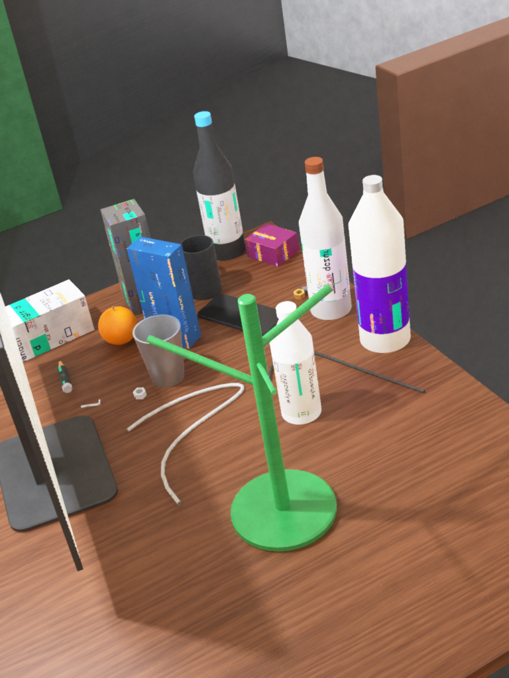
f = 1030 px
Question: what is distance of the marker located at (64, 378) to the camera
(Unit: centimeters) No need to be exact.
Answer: The marker located at (64, 378) sits about 181 centimetres away.

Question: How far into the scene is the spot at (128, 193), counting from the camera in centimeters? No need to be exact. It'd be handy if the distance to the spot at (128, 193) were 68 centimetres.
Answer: It's about 425 centimetres away.

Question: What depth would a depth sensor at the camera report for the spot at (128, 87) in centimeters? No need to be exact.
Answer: Estimated at 460 centimetres.

